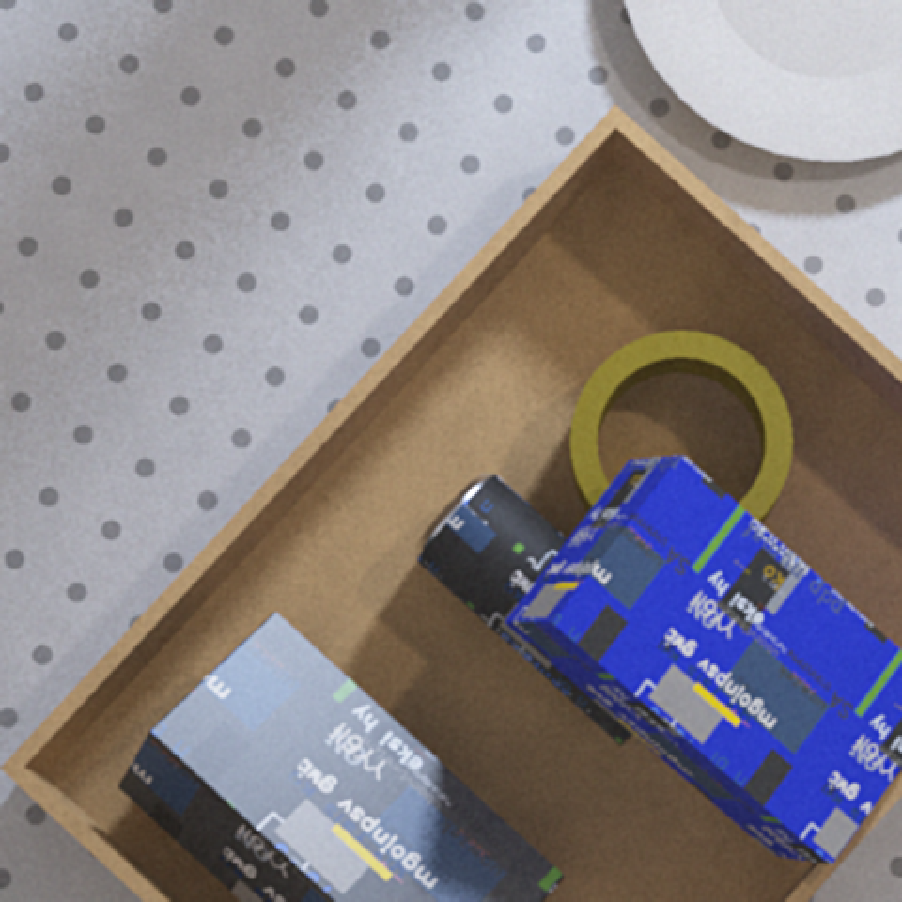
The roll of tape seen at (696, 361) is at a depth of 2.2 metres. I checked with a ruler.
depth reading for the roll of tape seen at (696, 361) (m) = 2.2
